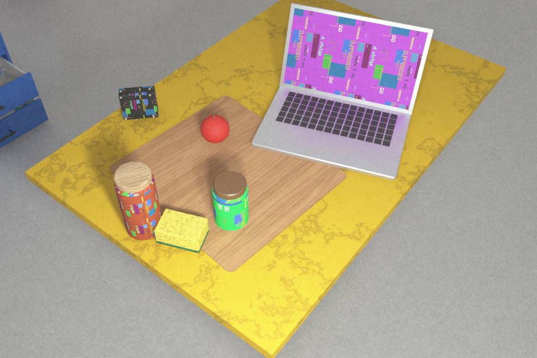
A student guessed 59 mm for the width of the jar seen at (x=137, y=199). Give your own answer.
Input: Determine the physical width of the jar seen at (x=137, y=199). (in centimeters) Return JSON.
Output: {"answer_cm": 6.7}
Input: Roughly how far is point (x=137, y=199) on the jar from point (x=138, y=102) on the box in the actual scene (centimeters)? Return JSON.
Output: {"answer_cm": 36.6}
